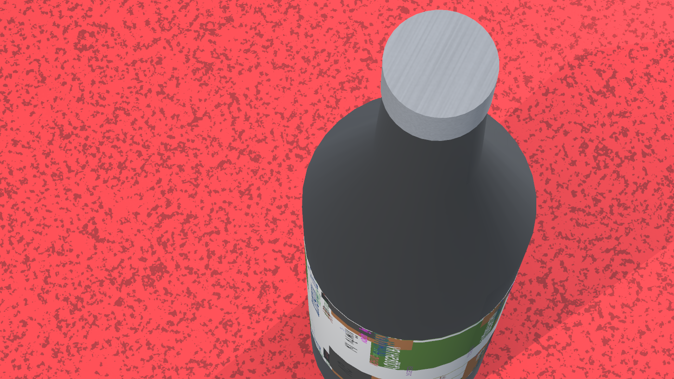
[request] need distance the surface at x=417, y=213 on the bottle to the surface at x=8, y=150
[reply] ~30.5 cm
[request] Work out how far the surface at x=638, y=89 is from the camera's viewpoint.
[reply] ~73.5 cm
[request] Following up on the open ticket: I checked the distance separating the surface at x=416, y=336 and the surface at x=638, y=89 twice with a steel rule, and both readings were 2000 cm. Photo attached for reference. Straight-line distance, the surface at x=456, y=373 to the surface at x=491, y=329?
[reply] ~3.6 cm
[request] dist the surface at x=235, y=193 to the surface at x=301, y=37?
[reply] ~8.1 cm
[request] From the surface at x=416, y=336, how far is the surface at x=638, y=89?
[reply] It looks closer to 24.3 cm, so I'd double-check that 2000 cm.
